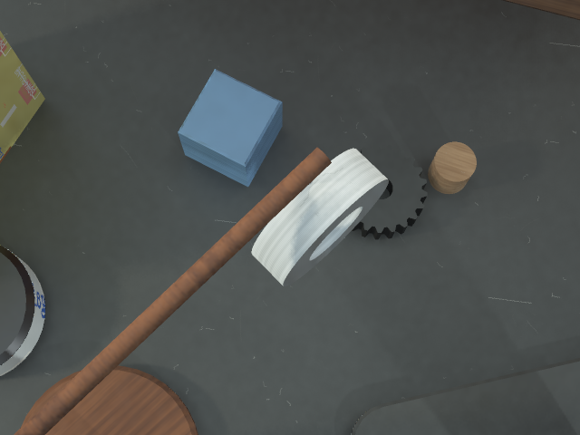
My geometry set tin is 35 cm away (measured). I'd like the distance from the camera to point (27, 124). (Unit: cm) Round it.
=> 62
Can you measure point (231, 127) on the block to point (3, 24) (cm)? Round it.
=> 19
